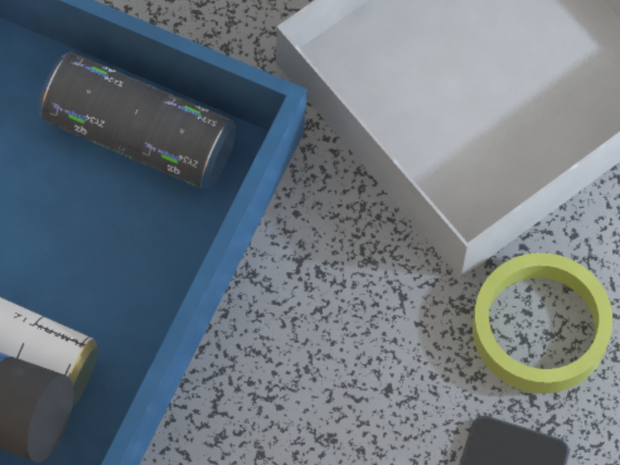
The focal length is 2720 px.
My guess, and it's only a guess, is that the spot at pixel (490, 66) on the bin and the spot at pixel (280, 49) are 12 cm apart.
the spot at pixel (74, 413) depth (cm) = 187
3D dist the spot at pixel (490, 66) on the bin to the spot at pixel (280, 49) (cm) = 16
